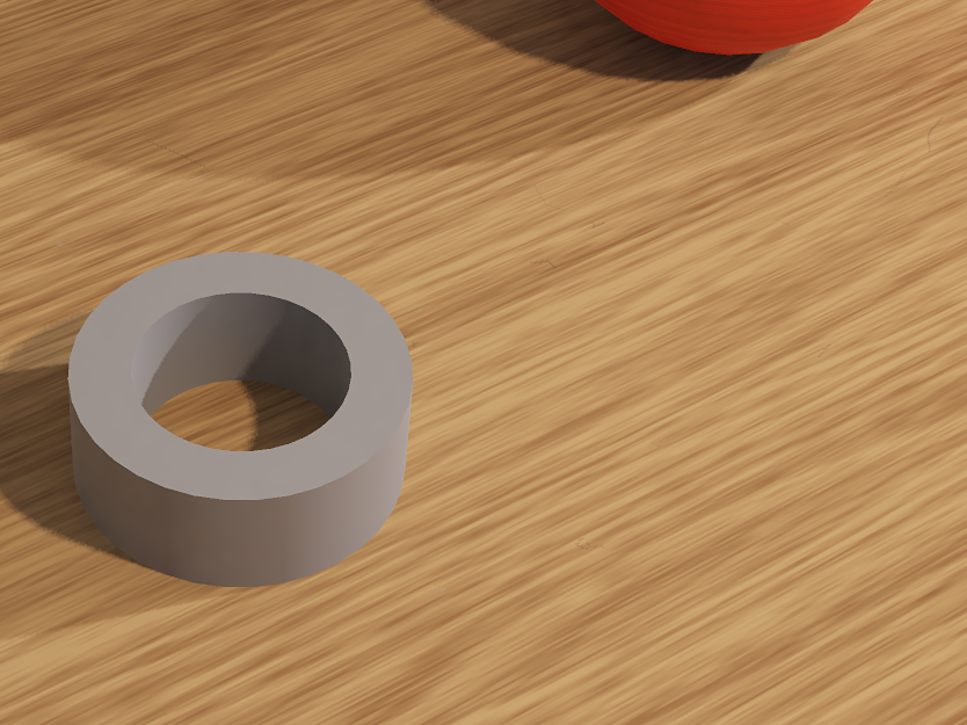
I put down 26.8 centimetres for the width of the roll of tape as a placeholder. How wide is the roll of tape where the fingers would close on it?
4.8 centimetres

